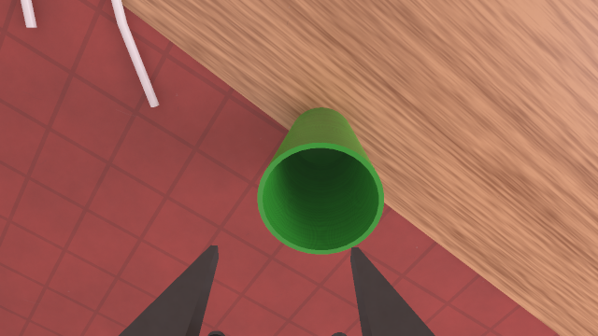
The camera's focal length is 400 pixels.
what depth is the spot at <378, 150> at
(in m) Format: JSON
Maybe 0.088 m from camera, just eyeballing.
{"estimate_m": 0.33}

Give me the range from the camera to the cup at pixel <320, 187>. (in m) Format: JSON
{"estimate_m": 0.302}

